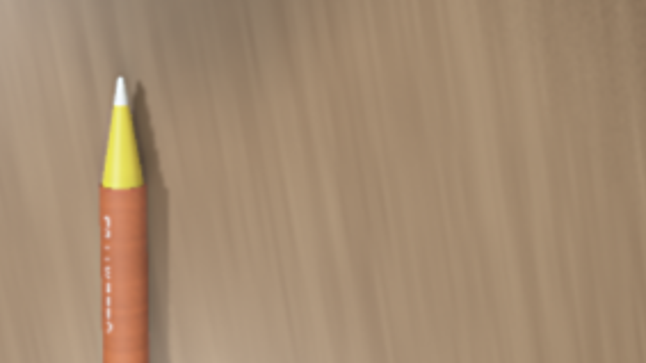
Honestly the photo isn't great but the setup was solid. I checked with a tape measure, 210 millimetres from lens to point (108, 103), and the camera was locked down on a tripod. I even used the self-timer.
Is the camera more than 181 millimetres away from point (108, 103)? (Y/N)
Y
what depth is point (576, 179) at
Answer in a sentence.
Point (576, 179) has a depth from the camera of 226 millimetres.
